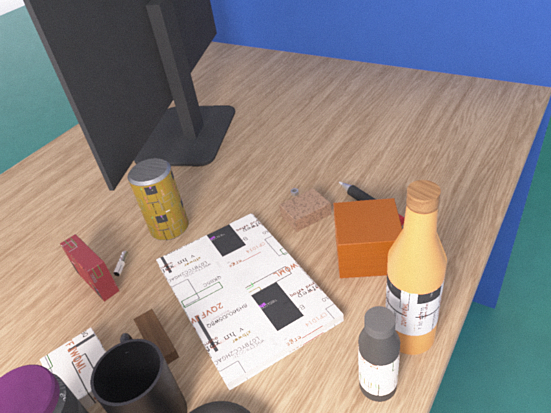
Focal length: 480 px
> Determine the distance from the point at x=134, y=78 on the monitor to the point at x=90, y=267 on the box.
12.6 inches
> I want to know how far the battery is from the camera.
29 inches
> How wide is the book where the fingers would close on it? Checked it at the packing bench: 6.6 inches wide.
6.6 inches
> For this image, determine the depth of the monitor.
31 inches
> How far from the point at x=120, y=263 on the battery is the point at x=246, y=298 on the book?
8.8 inches
